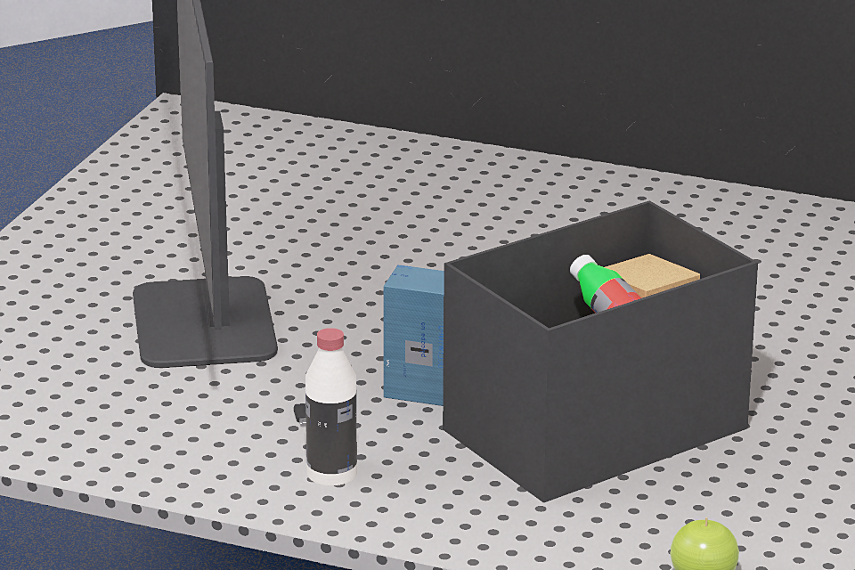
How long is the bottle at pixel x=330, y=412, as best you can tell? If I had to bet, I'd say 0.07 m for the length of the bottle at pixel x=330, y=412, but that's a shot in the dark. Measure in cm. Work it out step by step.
Distance ≈ 321.4 cm
Edges: (331, 328), (331, 484)
Size in pixels = 484 - 328 = 156 px
Focal length ≈ 2840 px
Actual size = distance · size in pixels / focal length = 321.4 · 156 / 2840 = 17.7 cm
